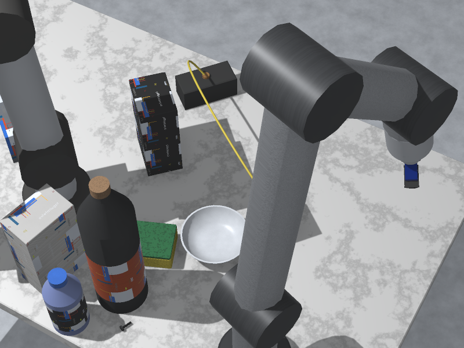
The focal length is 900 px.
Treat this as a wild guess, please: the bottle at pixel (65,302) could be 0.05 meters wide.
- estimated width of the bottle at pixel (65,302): 0.06 meters
